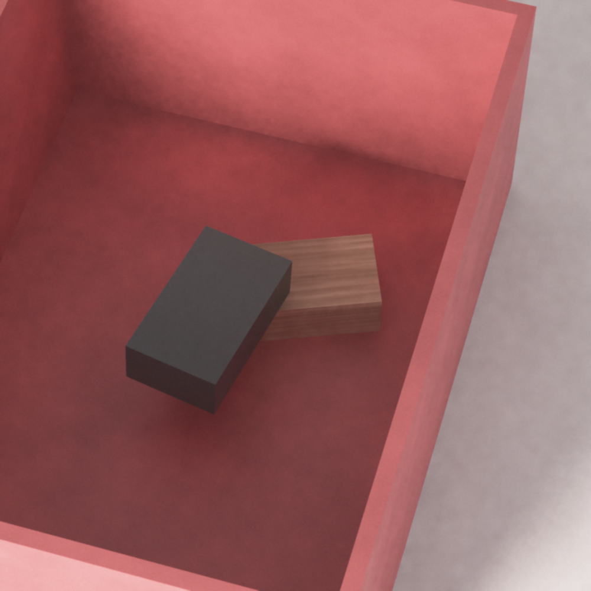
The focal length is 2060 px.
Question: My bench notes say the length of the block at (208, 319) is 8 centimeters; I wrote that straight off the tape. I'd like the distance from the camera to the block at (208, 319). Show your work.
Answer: Real size = 8.0 cm (your figure)
Edge pixels: (162, 391), (253, 245)
Size in pixels = √((253 - 162)² + (391 - 245)²) = 172 px
Depth = focal length · real size / size in pixels = 2060 · 8.0 / 172 = 95.8 cm
